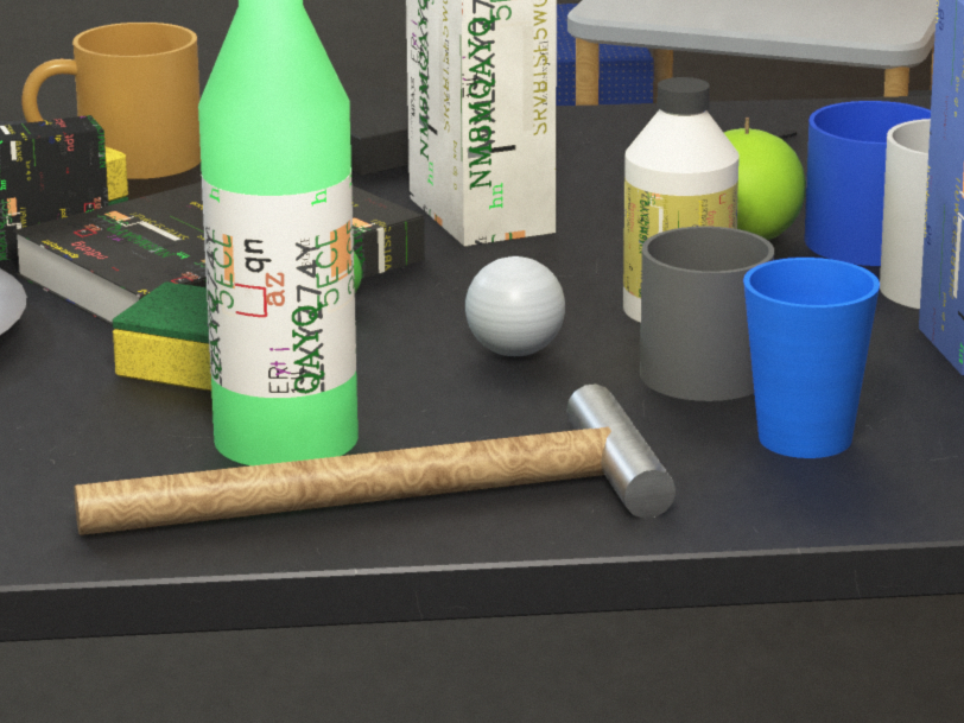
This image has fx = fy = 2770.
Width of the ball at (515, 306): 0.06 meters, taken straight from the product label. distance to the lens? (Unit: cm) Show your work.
Actual size ≈ 6.0 cm (from the question)
Opposite edges: (465, 306), (564, 306)
Apparent size = 564 - 465 = 99 px
Depth = focal length * actual size / apparent size = 2770 * 6.0 / 99 = 167.9 cm
